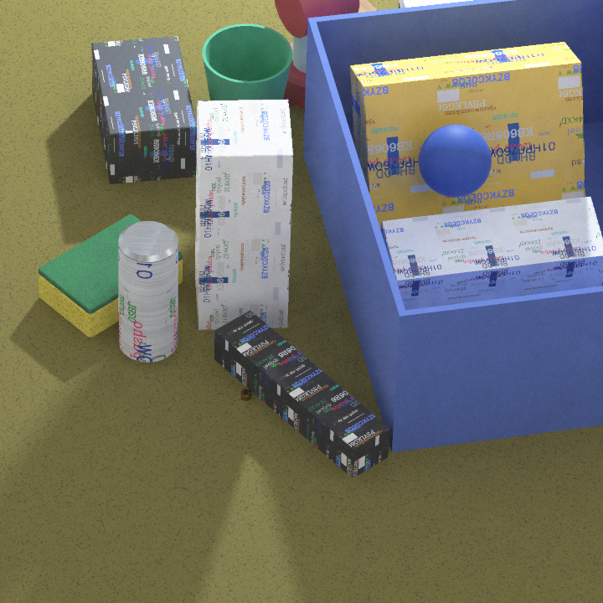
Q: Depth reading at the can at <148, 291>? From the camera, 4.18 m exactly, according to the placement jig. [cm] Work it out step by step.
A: Depth ≈ 418.0 cm (given)
So the depth is 418.0 cm.
